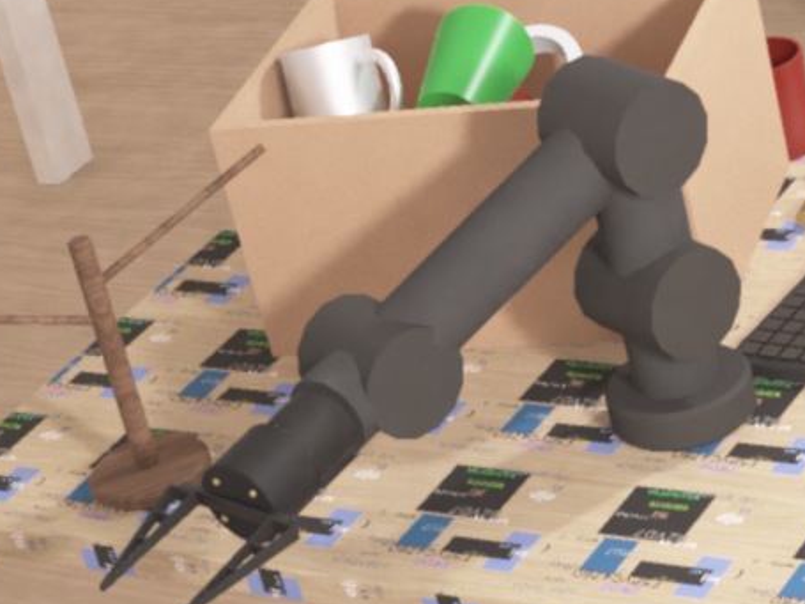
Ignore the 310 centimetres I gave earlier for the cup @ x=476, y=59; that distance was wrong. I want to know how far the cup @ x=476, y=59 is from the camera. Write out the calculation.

Physical span ≈ 8.3 cm
Edge pixels: (433, 52), (525, 77)
Span in the image = √((525 − 433)² + (77 − 52)²) = 95 px
Focal length ≈ 3130 px
Depth = focal length × physical span / span in the image = 3130 × 8.3 / 95 = 273.5 cm
